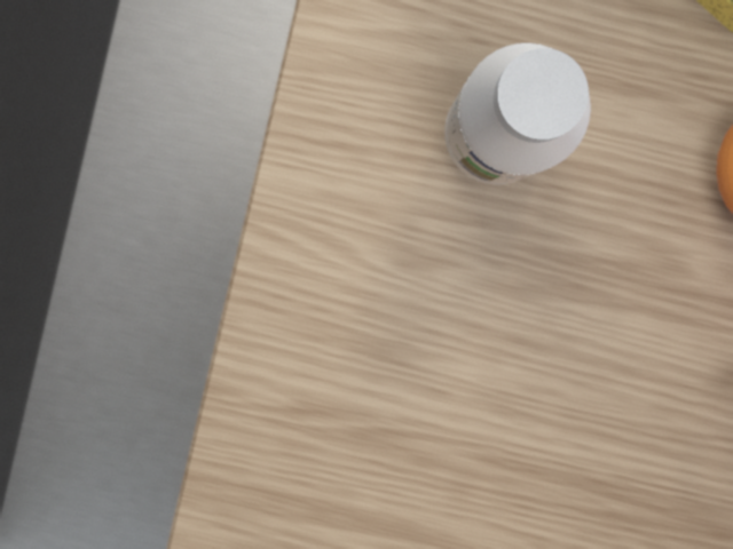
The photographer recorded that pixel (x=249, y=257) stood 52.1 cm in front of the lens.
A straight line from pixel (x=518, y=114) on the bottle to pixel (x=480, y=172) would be 9.3 cm long.
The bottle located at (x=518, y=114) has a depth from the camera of 38.5 cm.
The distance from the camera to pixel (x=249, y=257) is 52.1 cm.
